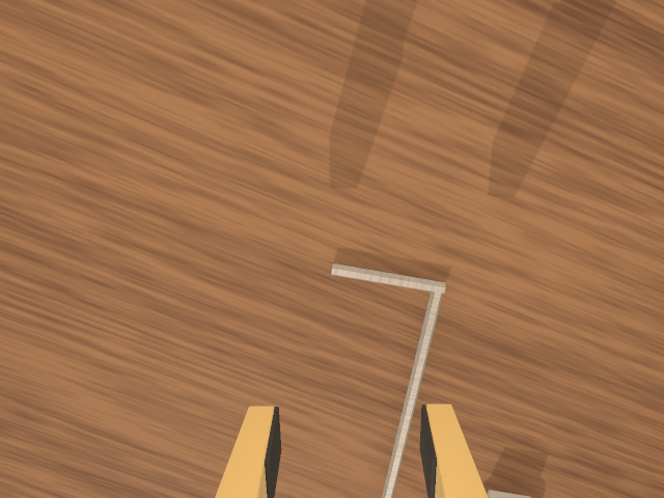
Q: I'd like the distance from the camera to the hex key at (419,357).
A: 0.144 m
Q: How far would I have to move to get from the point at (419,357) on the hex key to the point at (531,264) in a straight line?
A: 0.036 m
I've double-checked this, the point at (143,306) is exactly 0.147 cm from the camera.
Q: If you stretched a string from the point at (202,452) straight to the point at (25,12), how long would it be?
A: 0.115 m
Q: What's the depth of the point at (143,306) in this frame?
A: That 0.147 cm doesn't fit this picture. I'd estimate 0.147 m.
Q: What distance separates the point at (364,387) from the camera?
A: 0.151 m
